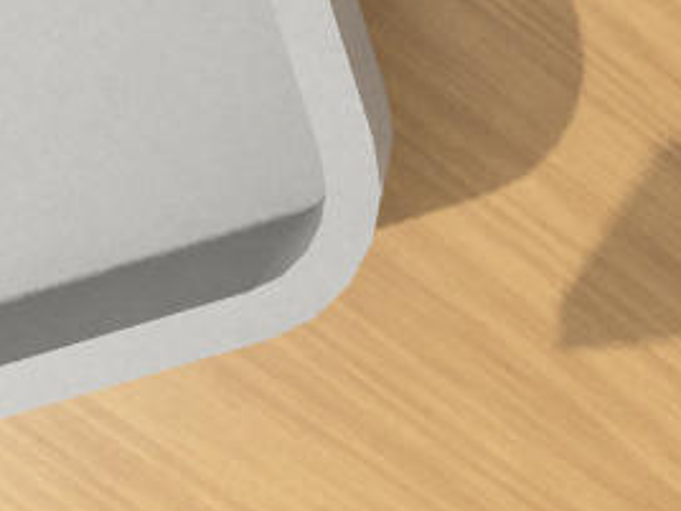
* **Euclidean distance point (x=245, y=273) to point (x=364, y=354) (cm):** 5
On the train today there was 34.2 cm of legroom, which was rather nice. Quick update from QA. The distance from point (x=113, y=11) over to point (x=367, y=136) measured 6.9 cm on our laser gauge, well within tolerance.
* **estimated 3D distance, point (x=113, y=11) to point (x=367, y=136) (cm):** 6.9
